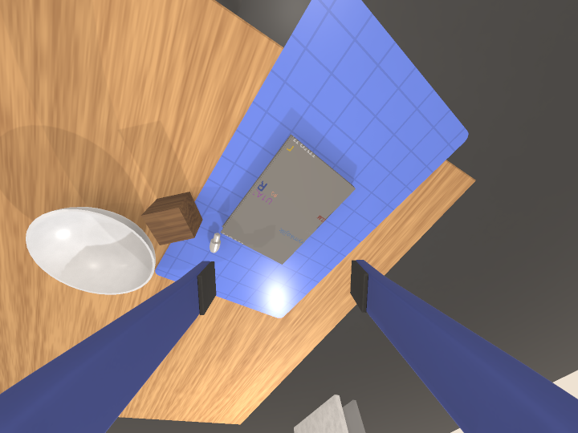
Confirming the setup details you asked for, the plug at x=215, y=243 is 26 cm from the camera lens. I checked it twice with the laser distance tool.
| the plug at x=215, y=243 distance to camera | 26 cm |
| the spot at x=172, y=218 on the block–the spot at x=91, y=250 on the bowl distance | 13.4 cm |
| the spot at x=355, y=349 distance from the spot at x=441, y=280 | 70.6 cm |
